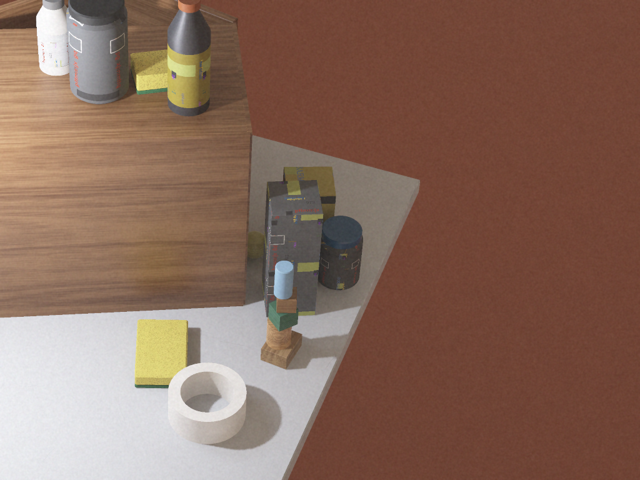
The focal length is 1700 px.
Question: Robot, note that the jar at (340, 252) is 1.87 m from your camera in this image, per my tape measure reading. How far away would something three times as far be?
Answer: That comes to 5.61 m.

